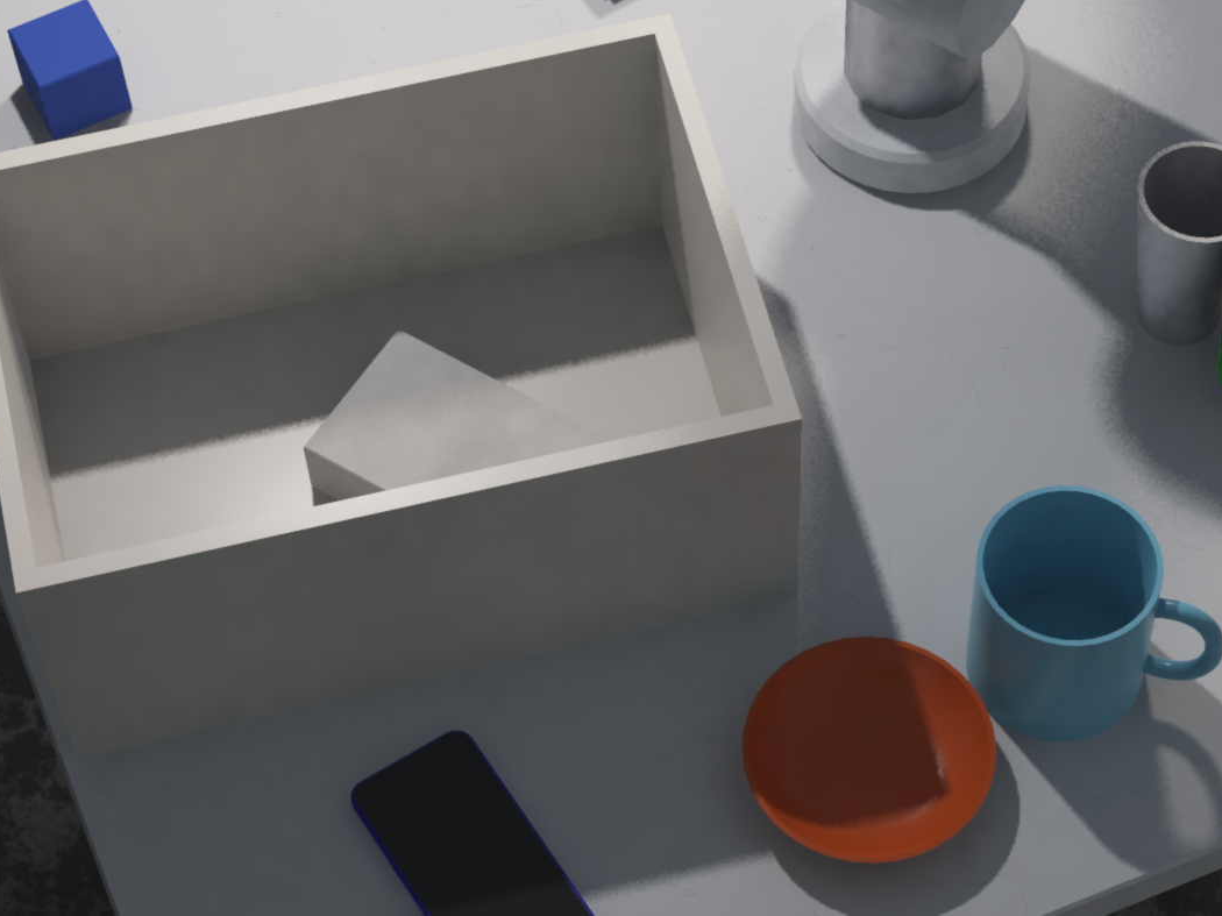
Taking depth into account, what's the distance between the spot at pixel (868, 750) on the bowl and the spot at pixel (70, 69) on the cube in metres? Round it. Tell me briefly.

Around 0.6 metres, point to point.

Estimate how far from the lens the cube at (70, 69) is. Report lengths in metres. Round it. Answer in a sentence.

The depth is 1.9 metres.

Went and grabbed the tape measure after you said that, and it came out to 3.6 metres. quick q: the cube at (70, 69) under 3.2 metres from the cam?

No.

